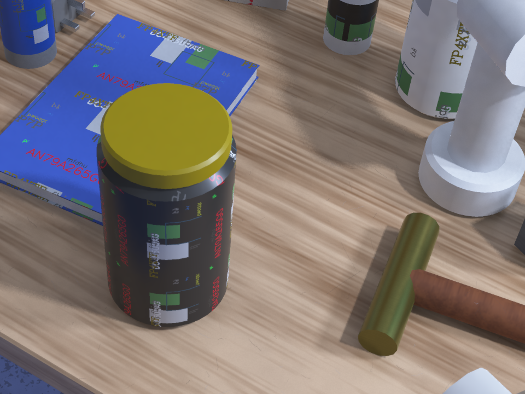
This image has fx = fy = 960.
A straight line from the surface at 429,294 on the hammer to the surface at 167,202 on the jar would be 8.1 inches long.
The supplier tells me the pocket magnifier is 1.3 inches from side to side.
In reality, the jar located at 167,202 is 3.2 inches wide.
